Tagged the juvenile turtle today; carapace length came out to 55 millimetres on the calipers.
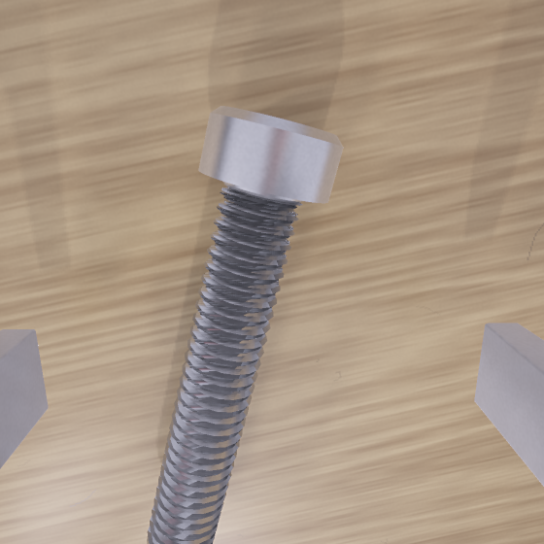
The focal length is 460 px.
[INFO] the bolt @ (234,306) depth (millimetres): 106
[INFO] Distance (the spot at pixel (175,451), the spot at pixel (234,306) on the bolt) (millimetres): 44
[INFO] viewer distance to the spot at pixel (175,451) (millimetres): 119
